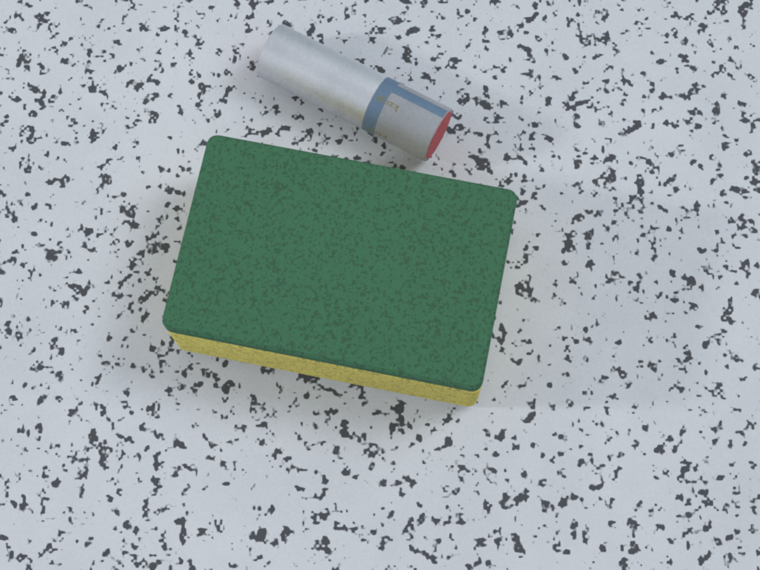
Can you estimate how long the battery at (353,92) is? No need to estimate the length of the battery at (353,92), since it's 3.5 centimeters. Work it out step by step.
True span = 3.5 cm (your figure)
There's nothing to calculate: the length is 3.5 cm.
